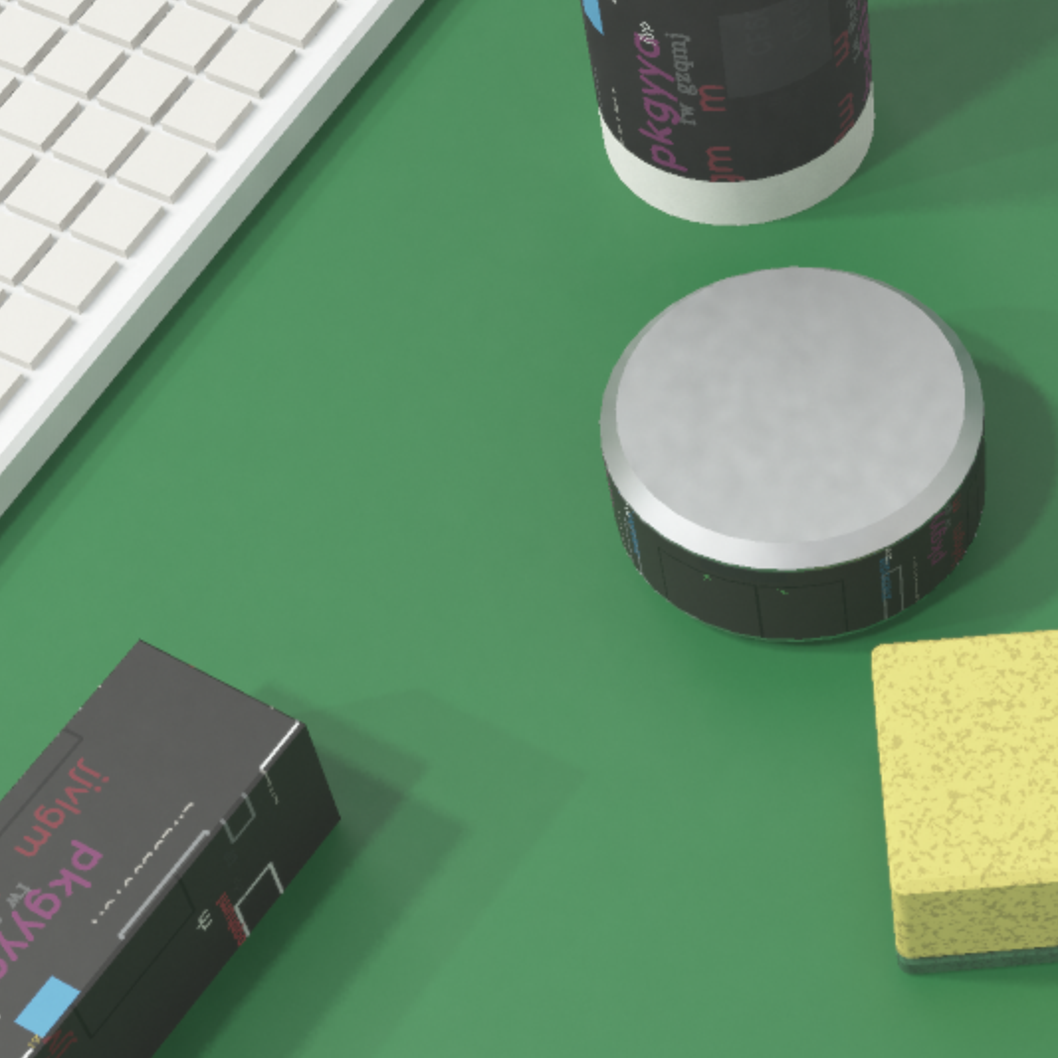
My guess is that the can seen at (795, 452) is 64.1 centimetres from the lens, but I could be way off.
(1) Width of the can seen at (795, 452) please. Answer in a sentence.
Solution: It measures about 8.3 centimetres.
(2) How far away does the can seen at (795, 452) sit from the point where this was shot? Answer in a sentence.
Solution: It's roughly 67.5 centimetres from the lens.
